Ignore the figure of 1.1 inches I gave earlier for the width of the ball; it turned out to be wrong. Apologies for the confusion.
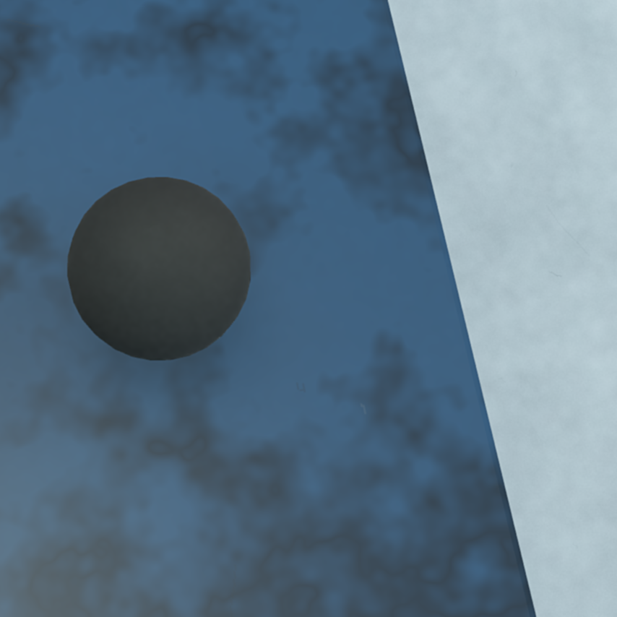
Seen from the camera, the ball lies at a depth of 20 inches.
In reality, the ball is 1.9 inches wide.
